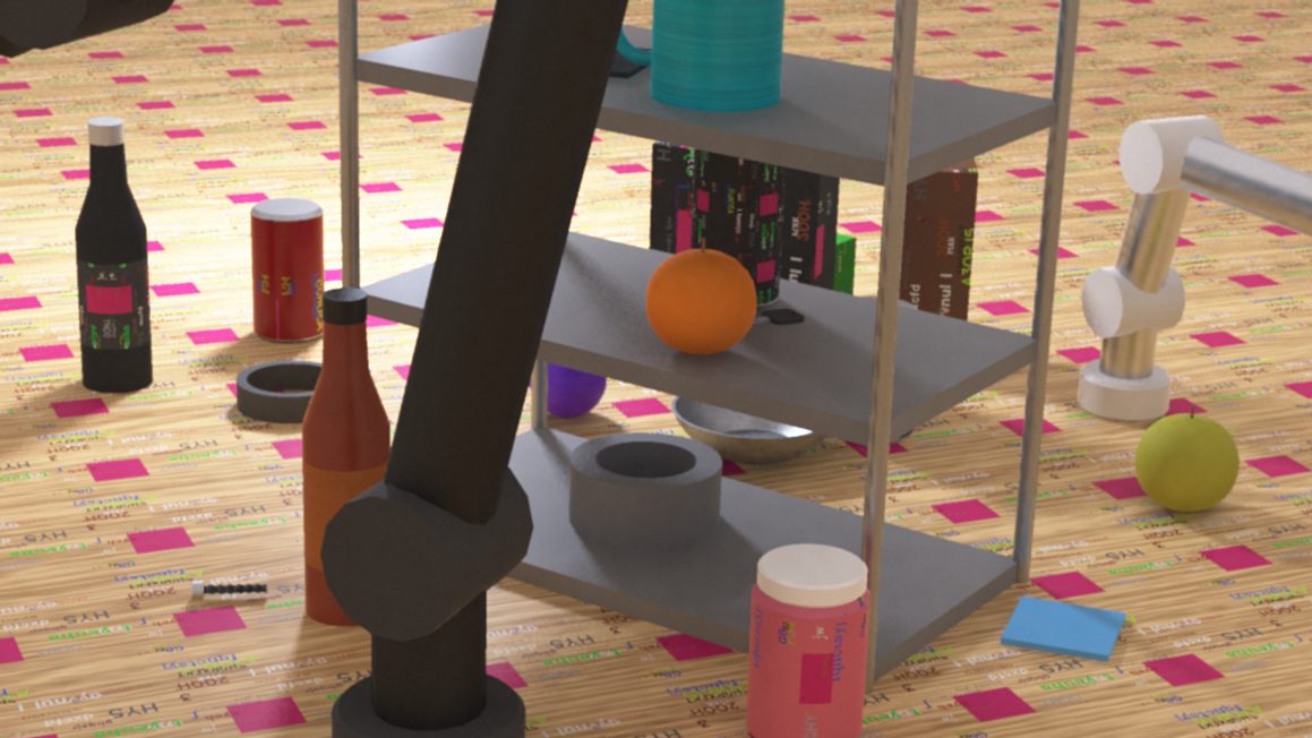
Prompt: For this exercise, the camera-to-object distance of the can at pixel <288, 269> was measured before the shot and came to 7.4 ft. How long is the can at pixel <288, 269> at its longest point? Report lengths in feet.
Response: 0.4 ft.

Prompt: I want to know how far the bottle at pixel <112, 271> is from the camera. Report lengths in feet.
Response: The depth is 6.9 ft.

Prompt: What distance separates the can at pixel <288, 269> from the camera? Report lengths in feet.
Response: The depth is 7.4 ft.

